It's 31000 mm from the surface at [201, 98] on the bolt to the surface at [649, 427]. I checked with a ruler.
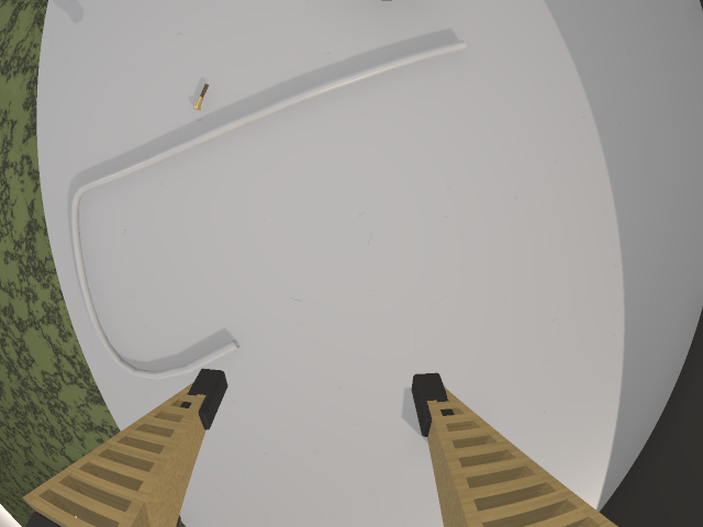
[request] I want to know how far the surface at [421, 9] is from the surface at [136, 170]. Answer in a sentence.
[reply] That's roughly 213 mm.
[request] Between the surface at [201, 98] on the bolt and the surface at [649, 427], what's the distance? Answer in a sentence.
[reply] That 31000 mm doesn't fit this picture. I'd estimate 692 mm.
